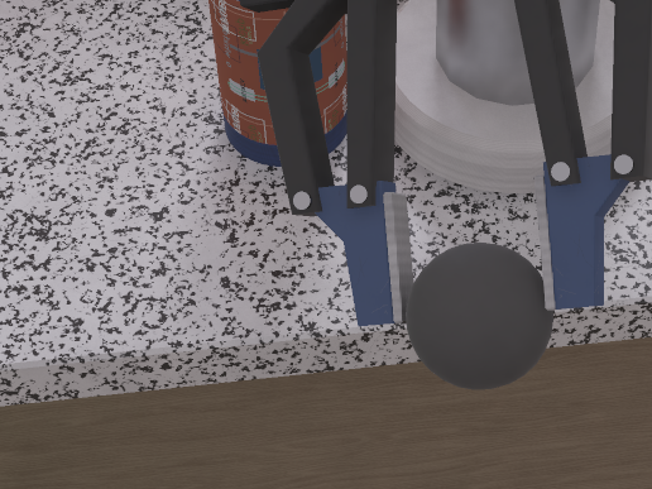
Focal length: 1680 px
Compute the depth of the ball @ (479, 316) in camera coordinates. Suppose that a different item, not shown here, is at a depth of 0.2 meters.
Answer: It's roughly 0.394 meters from the lens.
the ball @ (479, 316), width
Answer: Roughly 0.034 meters.
